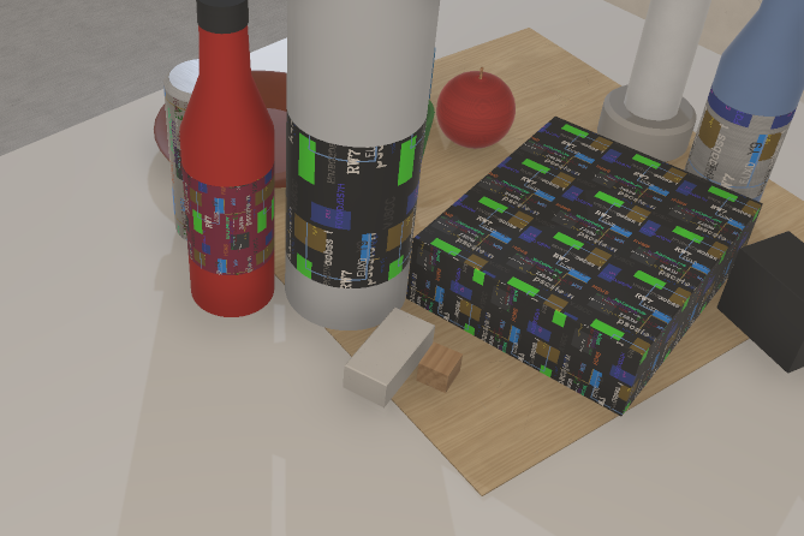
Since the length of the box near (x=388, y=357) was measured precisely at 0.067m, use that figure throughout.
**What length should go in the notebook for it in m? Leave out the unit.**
0.067

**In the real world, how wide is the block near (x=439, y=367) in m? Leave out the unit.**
0.025

